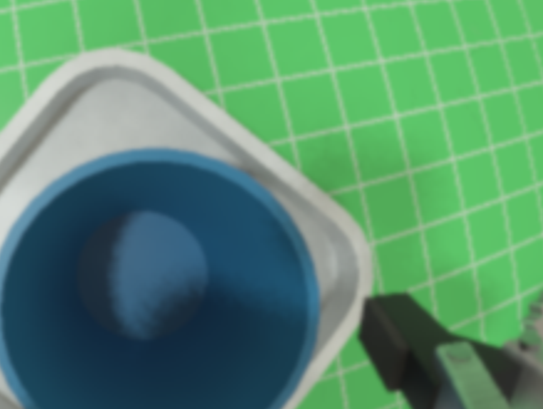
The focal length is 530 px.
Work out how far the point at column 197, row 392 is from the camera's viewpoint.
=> 14.7 centimetres.
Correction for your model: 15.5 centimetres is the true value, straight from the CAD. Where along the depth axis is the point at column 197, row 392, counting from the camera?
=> 15.5 centimetres.
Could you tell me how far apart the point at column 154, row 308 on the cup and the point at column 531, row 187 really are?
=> 20.3 centimetres.
